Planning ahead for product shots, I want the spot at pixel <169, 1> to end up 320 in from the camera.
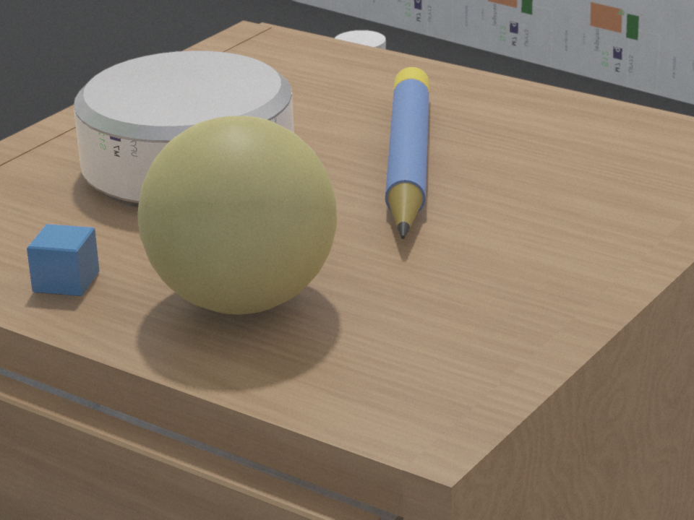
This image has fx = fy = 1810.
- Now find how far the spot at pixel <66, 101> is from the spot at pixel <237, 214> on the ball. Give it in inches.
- 129.2 in.
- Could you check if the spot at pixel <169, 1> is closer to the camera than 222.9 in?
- Yes.
